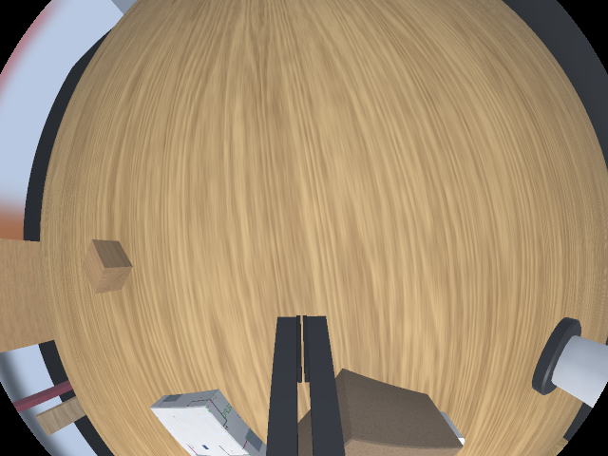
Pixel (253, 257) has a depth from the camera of 11.9 cm.
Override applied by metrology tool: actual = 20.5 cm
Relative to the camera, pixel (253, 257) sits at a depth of 20.5 cm.
